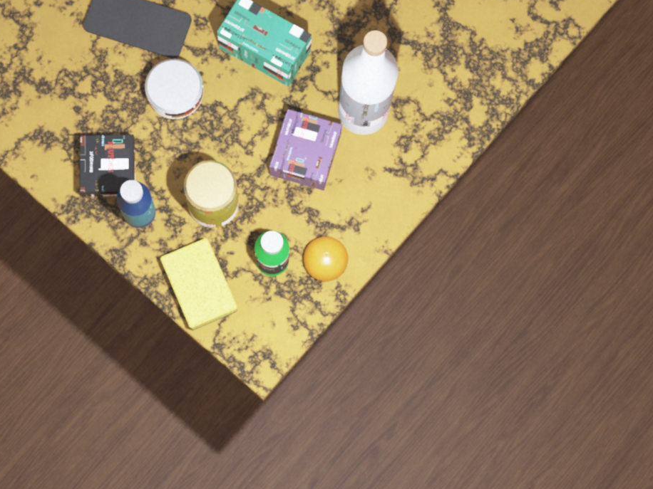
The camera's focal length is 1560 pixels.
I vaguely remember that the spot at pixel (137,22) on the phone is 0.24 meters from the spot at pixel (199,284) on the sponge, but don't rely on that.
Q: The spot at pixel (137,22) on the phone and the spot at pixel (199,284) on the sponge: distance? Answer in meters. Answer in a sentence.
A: As the crow flies, the spot at pixel (137,22) on the phone to the spot at pixel (199,284) on the sponge is 0.42 meters.
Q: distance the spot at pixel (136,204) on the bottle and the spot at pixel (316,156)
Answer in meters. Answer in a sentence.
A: From the spot at pixel (136,204) on the bottle to the spot at pixel (316,156) it is 0.27 meters.
